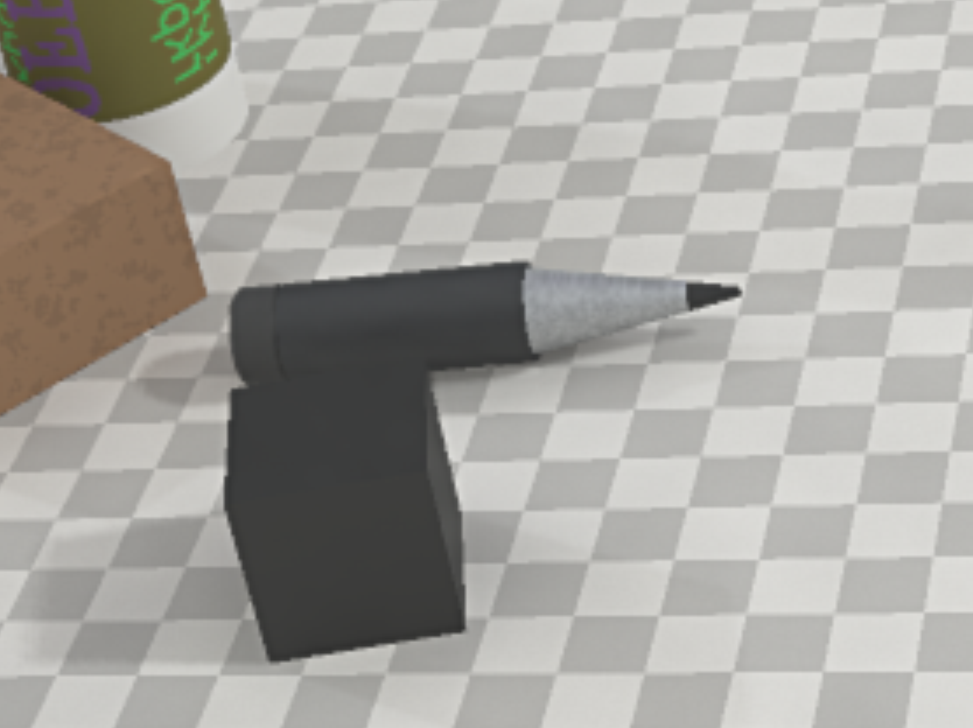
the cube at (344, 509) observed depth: 49.4 cm
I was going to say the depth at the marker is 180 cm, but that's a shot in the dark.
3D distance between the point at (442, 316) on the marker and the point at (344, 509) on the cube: 7.4 cm
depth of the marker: 55.7 cm
